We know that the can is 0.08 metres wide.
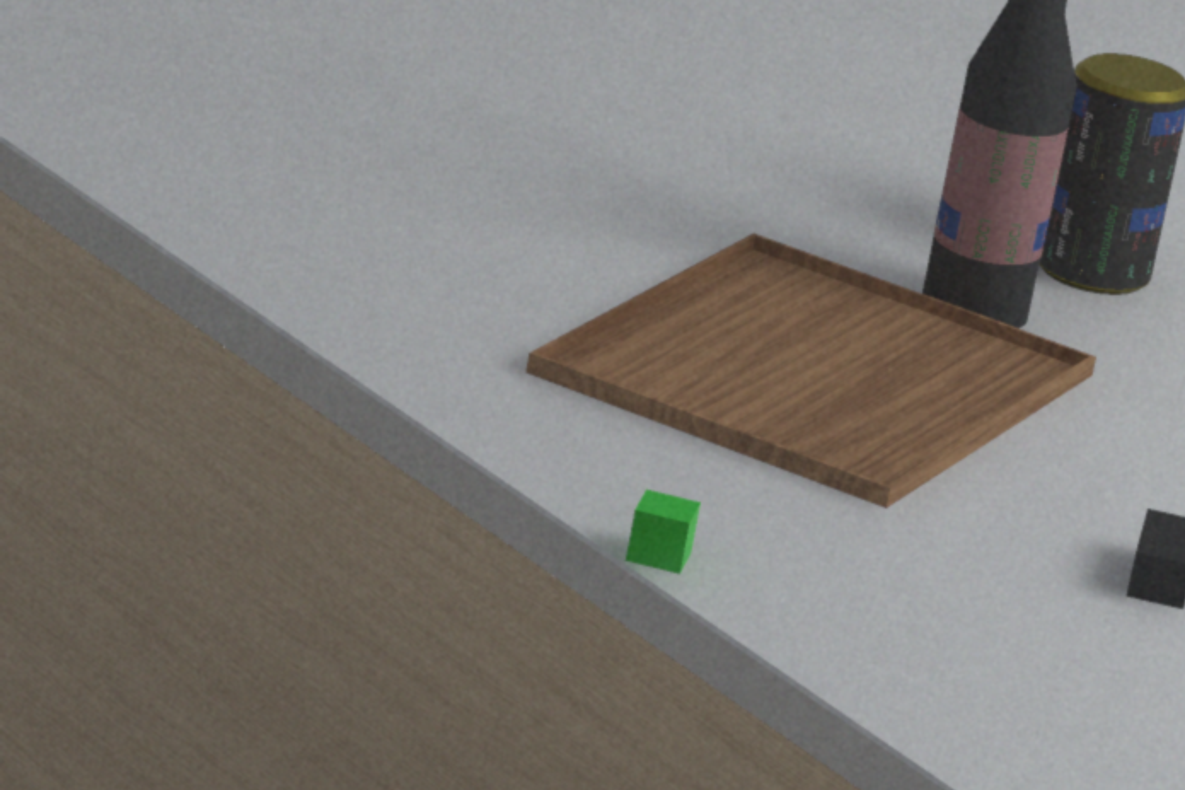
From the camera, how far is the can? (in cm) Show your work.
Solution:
True size ≈ 8.0 cm (from the question)
Opposite edges: (1061, 164), (1170, 184)
Size in the image = √((1170 − 1061)² + (184 − 164)²) = 111 px
Focal length ≈ 6150 px
Depth = focal length × true size ÷ size in the image = 6150 × 8.0 ÷ 111 = 443.2 cm
